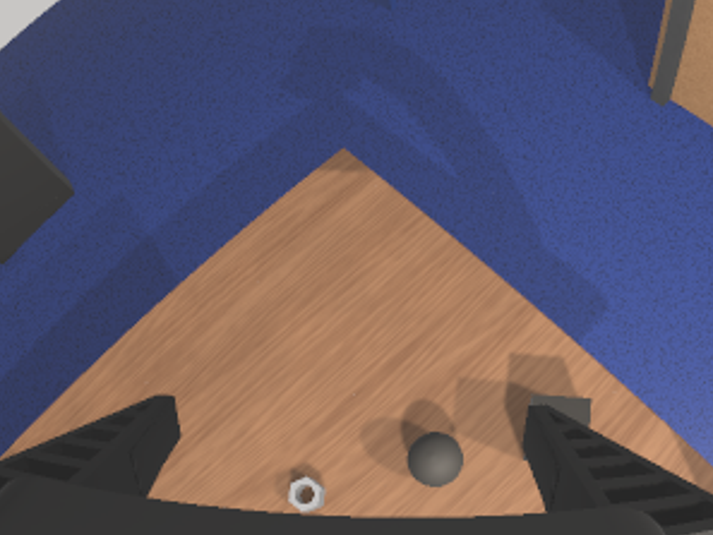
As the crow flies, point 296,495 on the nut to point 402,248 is 243 millimetres.
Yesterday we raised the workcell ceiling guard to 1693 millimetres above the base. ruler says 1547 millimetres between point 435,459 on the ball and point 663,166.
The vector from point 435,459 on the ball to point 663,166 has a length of 1547 millimetres.
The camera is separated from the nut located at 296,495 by 404 millimetres.
